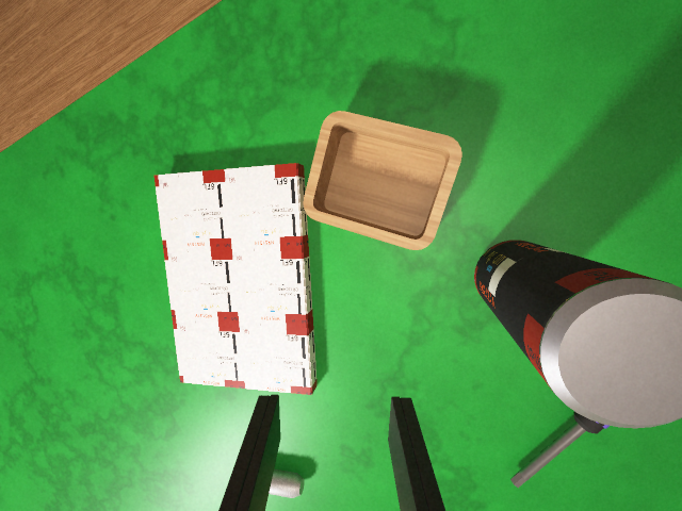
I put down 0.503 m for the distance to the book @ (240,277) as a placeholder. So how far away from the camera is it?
About 0.264 m

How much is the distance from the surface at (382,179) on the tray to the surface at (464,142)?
About 0.063 m

